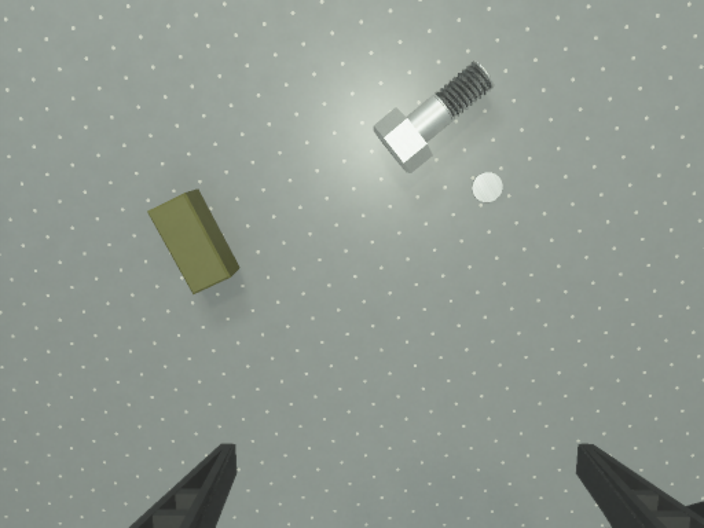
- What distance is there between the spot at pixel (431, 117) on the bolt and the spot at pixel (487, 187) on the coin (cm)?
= 6.2
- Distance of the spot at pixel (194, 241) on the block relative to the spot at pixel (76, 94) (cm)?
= 11.9
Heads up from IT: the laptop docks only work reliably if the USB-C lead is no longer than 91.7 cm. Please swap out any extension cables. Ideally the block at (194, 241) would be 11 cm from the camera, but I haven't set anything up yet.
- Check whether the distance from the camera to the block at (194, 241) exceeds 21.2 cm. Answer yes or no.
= yes
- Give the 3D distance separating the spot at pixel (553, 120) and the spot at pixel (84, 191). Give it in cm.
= 29.9
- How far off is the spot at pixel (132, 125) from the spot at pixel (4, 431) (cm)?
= 24.2
